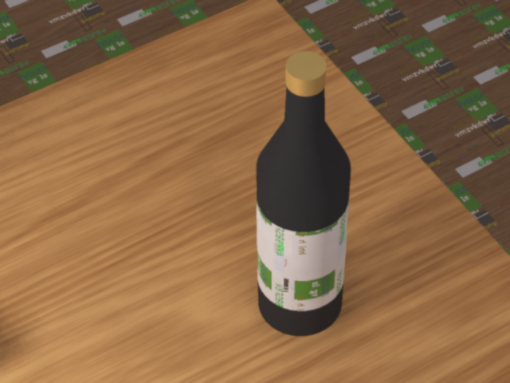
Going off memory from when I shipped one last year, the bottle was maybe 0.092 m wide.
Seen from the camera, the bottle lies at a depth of 1.096 m.
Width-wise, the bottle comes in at 0.074 m.
